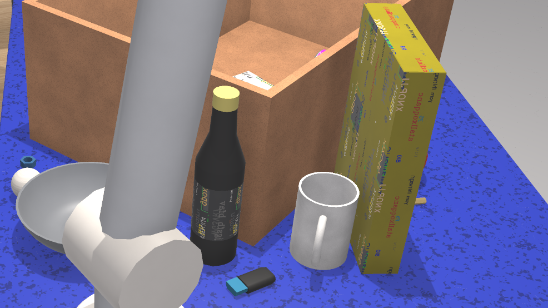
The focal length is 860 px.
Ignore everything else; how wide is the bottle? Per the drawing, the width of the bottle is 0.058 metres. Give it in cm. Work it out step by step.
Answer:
Physical size = 5.8 cm (your figure)
There's nothing to calculate: the width is 5.8 cm.
